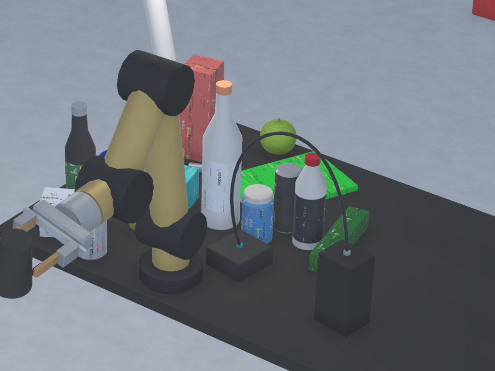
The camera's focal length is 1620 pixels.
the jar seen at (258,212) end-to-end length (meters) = 0.1
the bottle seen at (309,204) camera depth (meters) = 3.05
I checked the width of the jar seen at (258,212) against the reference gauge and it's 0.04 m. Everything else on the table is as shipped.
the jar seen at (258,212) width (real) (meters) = 0.04
